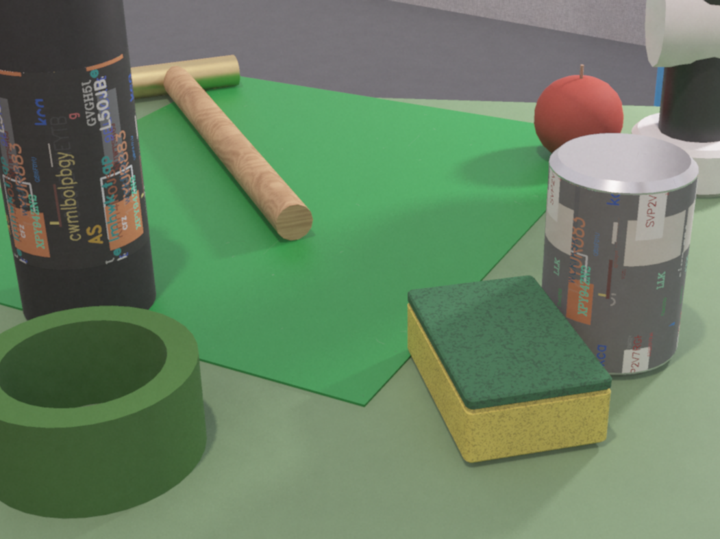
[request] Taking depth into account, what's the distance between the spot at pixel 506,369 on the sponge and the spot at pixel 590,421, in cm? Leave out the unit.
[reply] 4.6
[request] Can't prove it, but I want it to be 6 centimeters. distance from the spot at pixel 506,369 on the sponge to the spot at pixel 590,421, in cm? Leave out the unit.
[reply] 4.6
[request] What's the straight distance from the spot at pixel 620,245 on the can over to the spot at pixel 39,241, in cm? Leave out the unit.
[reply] 30.5
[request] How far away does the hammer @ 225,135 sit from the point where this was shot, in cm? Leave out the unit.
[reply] 85.2
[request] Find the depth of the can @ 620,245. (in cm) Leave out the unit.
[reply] 56.1
